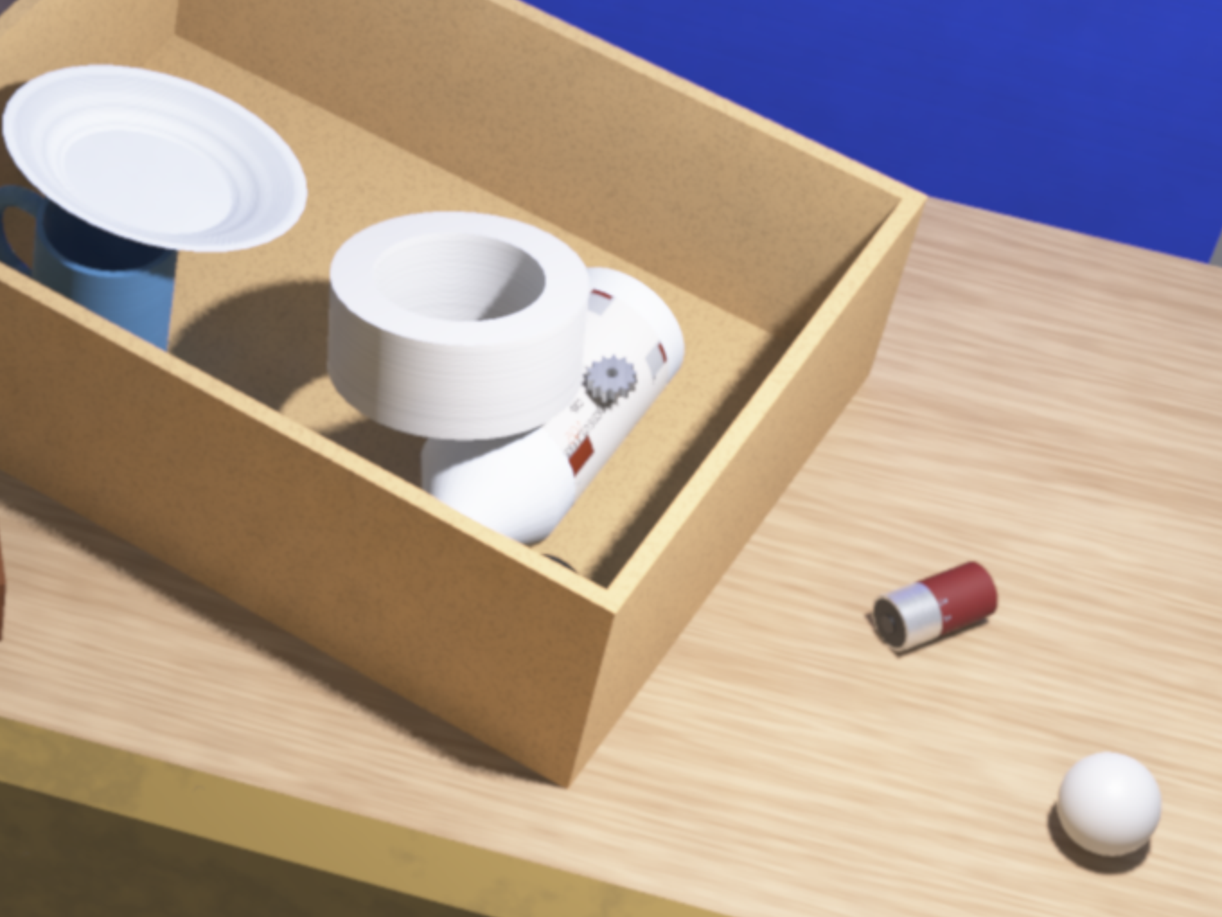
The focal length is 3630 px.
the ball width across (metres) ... 0.04
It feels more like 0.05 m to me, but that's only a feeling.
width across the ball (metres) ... 0.04
